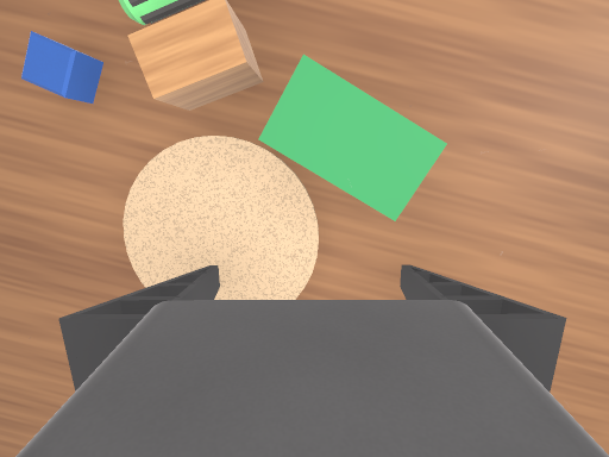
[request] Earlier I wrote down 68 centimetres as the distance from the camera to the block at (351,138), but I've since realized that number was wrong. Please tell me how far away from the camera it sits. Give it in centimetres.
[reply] 12.1 centimetres
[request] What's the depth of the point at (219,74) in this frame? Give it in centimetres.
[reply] 12.1 centimetres
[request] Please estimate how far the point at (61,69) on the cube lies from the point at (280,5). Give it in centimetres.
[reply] 9.5 centimetres
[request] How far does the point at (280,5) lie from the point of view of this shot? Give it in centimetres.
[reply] 14.4 centimetres
